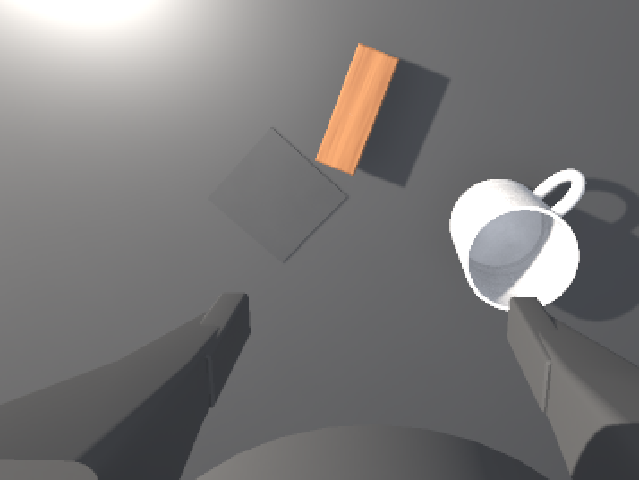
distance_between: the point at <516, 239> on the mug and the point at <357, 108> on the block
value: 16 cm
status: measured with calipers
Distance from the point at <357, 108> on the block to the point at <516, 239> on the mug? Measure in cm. 16
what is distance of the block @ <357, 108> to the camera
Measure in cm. 28.9
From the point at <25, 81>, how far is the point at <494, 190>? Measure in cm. 34.6
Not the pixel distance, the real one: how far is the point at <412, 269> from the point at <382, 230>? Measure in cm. 4.1
